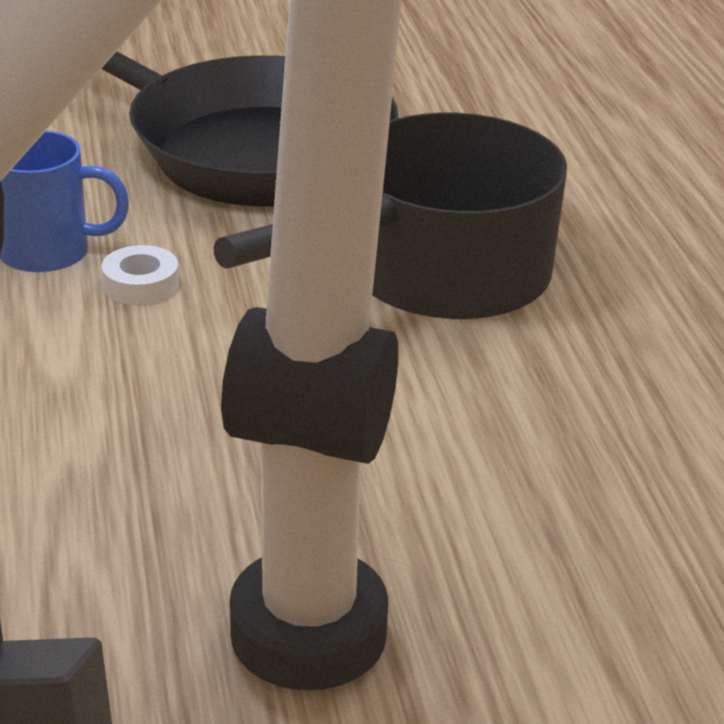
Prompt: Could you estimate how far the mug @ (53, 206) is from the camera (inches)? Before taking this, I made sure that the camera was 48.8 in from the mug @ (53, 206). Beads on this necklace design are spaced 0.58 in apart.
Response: 48.8 in

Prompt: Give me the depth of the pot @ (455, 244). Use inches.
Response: Around 46.8 in

